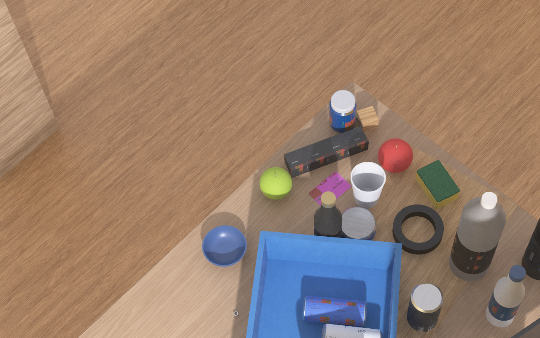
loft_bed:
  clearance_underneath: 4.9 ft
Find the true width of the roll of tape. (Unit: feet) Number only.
0.4

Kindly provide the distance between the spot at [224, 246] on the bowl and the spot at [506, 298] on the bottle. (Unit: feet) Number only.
2.1

